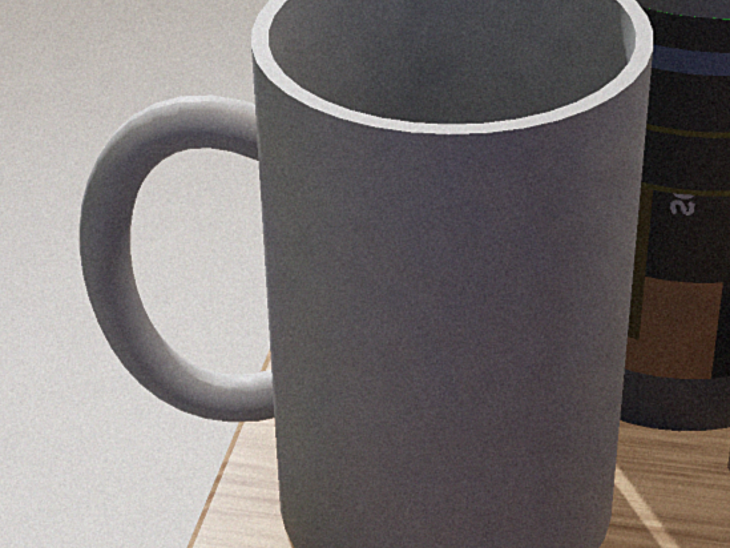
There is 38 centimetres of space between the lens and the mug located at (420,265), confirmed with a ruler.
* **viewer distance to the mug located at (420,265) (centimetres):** 38
